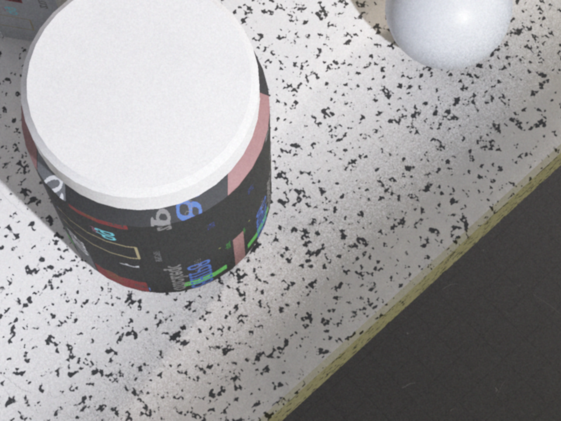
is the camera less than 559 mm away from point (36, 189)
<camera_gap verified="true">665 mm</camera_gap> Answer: no
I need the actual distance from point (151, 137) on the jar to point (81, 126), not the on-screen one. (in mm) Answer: 25 mm
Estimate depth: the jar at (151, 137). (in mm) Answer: 531 mm
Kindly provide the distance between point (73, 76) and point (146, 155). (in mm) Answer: 40 mm
